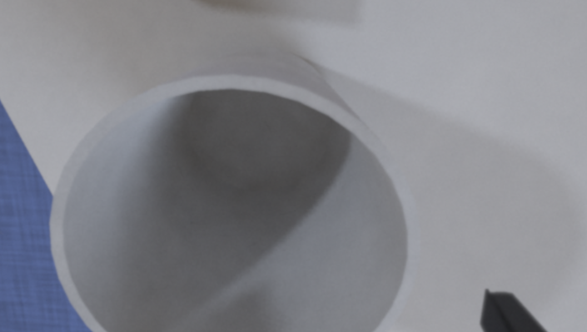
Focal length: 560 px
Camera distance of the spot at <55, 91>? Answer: 21.9 centimeters.
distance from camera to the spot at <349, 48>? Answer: 21.1 centimeters.
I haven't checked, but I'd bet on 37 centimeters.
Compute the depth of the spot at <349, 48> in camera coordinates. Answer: 21.1 centimeters.
